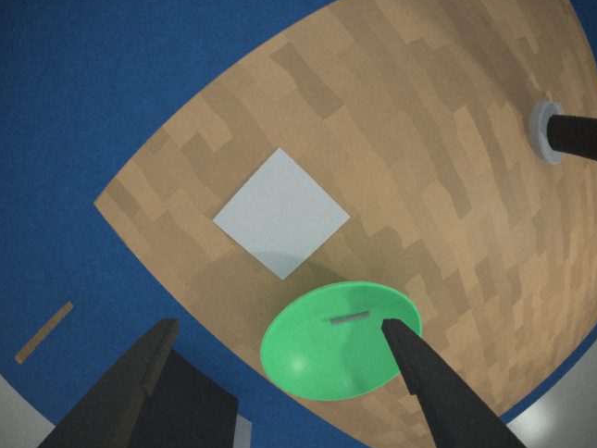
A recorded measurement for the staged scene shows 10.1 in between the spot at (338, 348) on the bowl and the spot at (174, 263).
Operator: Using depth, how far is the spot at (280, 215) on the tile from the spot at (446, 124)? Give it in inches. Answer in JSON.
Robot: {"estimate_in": 8.9}
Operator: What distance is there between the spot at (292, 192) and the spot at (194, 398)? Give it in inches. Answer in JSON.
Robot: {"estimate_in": 64}
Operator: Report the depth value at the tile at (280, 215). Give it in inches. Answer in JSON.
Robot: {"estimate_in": 11.7}
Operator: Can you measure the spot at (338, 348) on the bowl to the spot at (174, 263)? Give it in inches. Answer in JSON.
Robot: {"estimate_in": 10.1}
